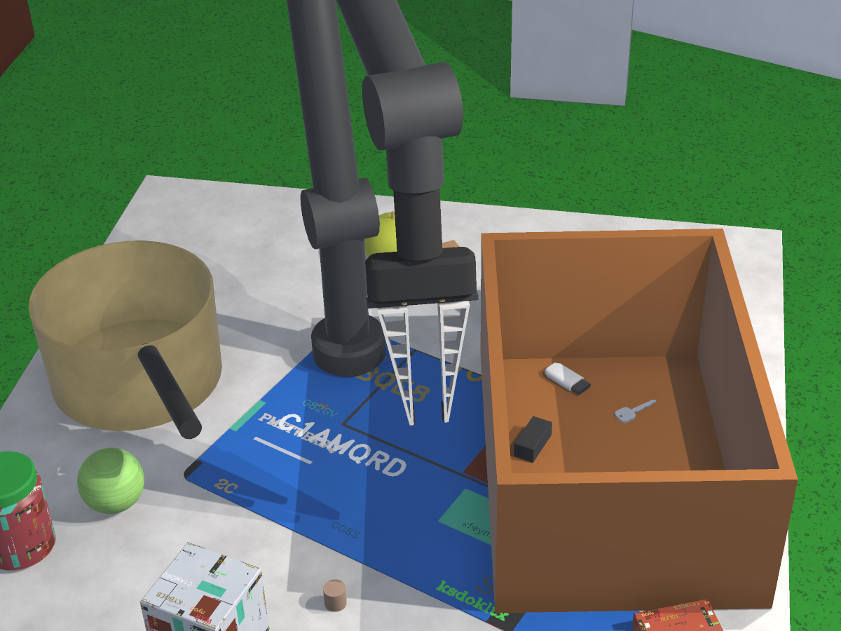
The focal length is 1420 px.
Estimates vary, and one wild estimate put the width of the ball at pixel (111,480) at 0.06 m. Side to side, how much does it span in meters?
0.07 m

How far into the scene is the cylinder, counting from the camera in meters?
1.33 m

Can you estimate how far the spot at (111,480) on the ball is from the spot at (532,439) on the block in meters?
0.43 m

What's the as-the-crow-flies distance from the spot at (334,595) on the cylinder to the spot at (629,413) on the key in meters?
0.4 m

